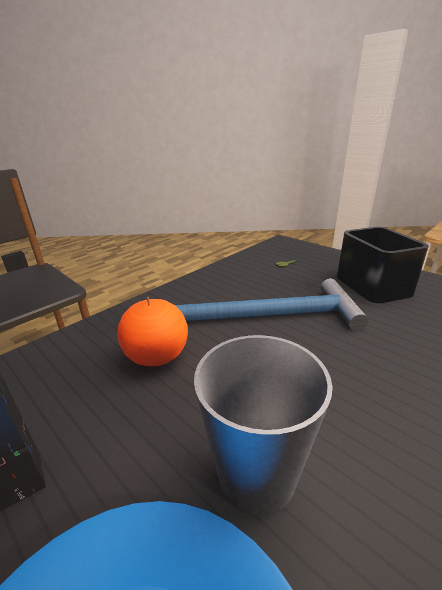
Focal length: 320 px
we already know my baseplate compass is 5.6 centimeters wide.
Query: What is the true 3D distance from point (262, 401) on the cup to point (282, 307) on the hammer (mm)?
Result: 214
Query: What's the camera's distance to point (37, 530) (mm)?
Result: 240
